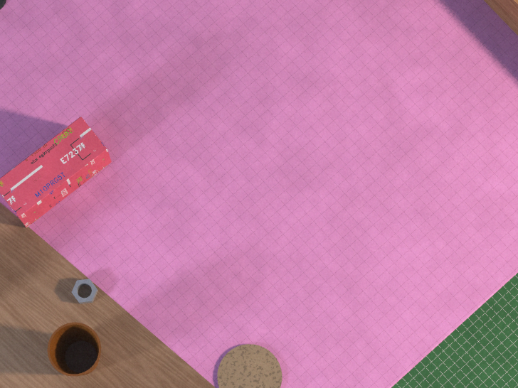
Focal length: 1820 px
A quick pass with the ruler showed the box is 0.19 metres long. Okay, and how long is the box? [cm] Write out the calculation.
Real size ≈ 19.0 cm (your figure)
So the length is 19.0 cm.
